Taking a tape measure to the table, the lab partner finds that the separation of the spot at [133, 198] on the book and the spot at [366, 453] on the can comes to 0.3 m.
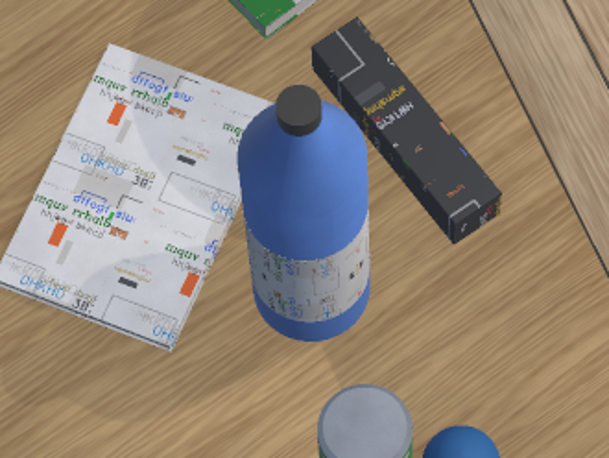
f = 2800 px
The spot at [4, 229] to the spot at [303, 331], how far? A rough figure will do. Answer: Straight line: 0.2 m.
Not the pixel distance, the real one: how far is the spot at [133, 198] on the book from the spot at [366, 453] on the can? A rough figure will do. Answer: Using the given value, 0.3 m.
